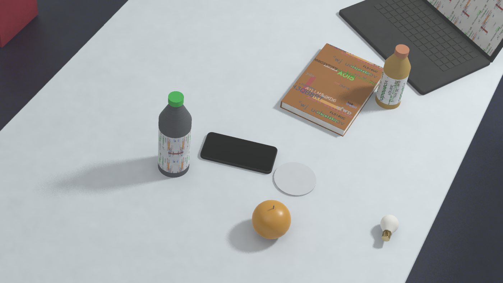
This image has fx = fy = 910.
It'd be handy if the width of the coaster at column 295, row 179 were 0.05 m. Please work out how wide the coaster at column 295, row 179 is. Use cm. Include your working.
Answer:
Distance from the camera ≈ 187.4 cm
Edges: (273, 179), (315, 179)
Apparent size = 315 − 273 = 42 px
Actual size = distance from the camera × apparent size / focal length = 187.4 × 42 / 910 = 8.6 cm
